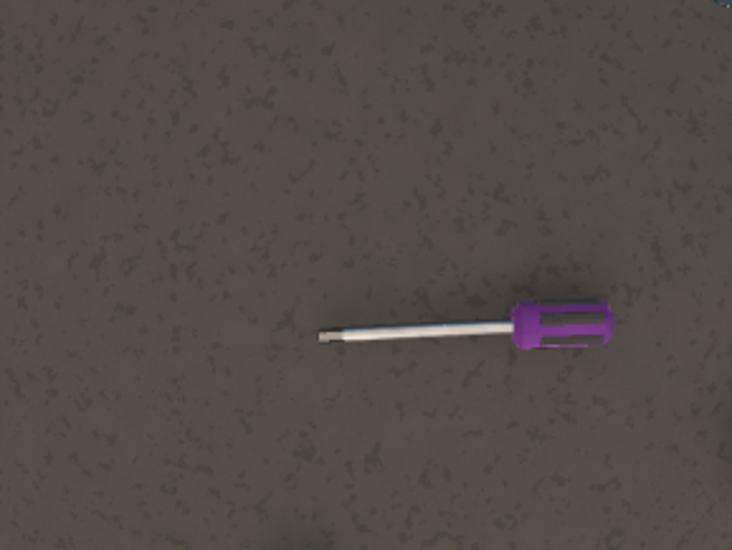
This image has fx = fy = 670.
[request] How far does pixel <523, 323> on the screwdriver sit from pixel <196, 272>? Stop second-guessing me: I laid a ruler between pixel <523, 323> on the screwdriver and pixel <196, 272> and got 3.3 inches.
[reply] 3.3 inches
